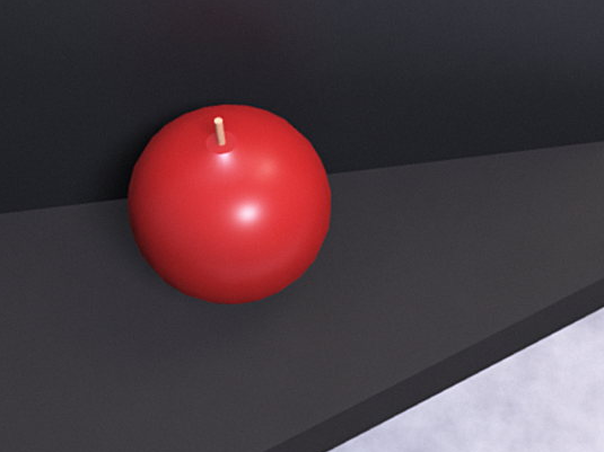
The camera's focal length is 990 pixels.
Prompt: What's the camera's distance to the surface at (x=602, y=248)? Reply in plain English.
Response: The camera is 368 millimetres from the surface at (x=602, y=248).

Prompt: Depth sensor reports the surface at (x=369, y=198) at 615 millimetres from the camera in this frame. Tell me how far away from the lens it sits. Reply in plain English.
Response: Depth: 615 millimetres.

